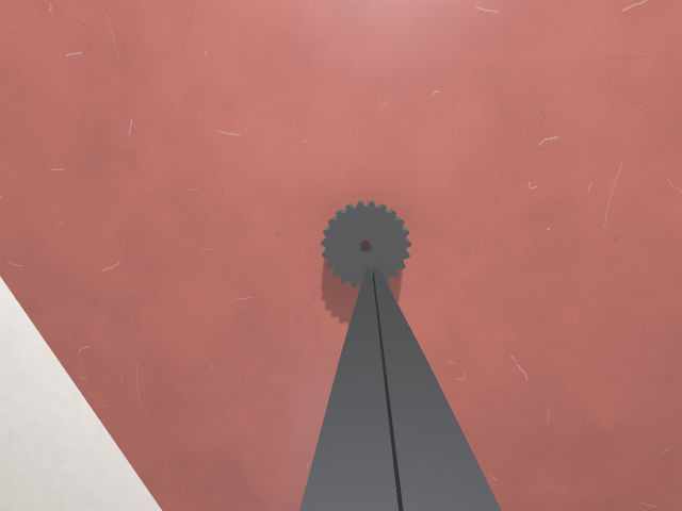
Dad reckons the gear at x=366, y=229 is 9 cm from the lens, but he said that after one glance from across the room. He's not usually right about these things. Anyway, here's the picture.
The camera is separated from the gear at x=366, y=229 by 17 cm.
